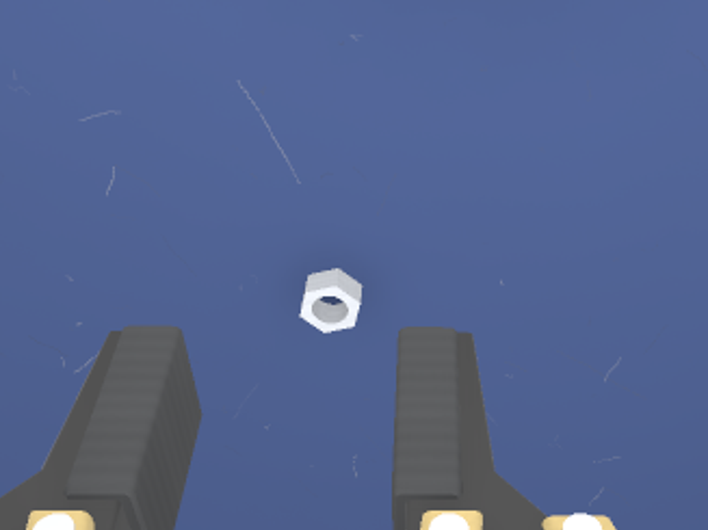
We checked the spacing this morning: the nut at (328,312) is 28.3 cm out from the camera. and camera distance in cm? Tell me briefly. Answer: The camera is separated from the nut at (328,312) by 28.3 cm.
